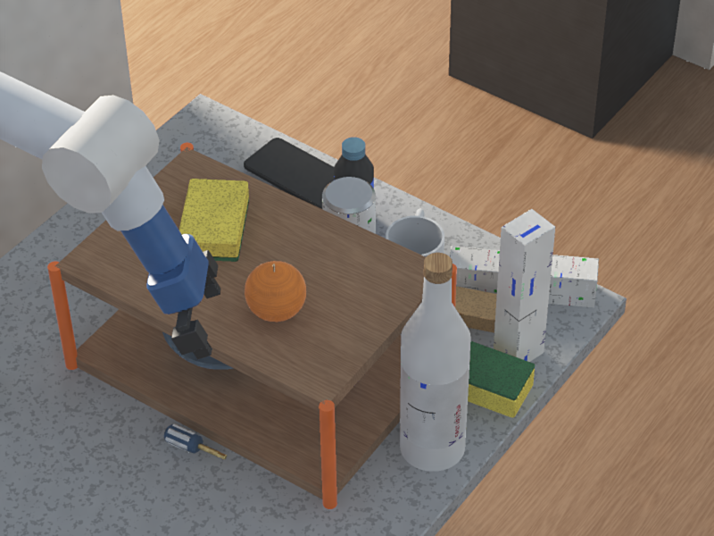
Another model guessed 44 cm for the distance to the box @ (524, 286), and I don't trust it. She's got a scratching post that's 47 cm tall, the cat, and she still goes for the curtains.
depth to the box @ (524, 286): 210 cm.
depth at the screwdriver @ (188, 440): 210 cm.
